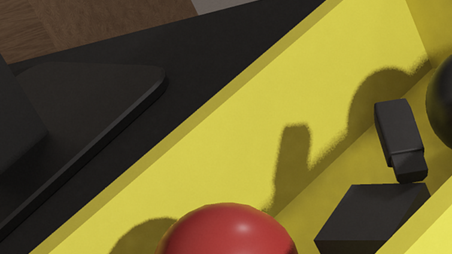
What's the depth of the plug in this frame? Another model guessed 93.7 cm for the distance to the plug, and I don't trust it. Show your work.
Physical size ≈ 1.9 cm
Edge pixels: (381, 147), (419, 135)
Apparent size = √((419 - 381)² + (147 - 135)²) = 40 px
Focal length ≈ 1290 px
Depth = focal length × physical size / apparent size = 1290 × 1.9 / 40 = 61.3 cm
